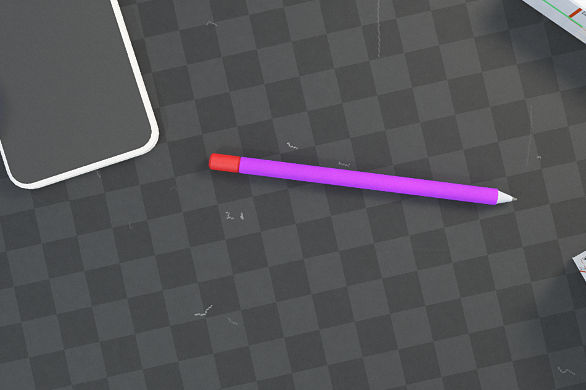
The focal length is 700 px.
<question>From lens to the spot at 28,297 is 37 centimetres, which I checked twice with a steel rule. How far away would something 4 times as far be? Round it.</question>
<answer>That comes to 148 centimetres.</answer>
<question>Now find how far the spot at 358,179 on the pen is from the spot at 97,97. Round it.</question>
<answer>A string stretched from the spot at 358,179 on the pen to the spot at 97,97 would measure 14 centimetres.</answer>
